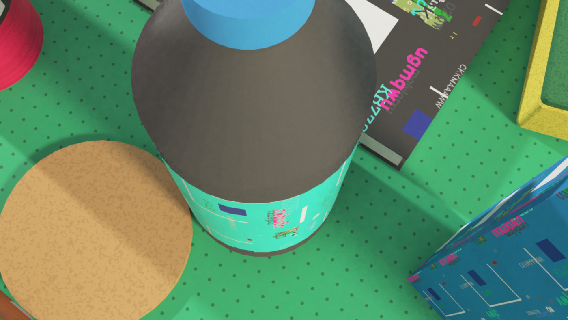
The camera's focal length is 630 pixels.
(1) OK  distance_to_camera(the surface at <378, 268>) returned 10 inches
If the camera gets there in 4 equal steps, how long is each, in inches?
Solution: 2.5 inches
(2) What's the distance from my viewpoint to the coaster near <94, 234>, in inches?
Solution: ~10 inches
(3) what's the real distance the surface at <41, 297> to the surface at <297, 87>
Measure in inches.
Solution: ~6.4 inches
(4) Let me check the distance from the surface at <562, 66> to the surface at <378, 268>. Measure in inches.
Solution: ~4.2 inches
